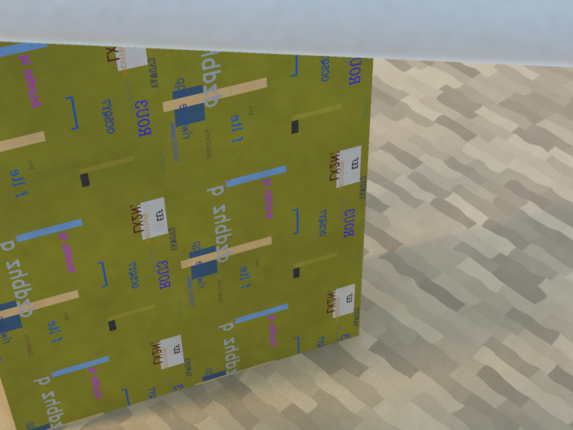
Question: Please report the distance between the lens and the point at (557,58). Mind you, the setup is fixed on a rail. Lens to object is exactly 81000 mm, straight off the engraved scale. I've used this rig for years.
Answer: Roughly 338 mm. The 81000 mm figure must have the wrong number or unit.

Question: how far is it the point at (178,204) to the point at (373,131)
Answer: 291 mm

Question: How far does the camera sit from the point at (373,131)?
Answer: 801 mm

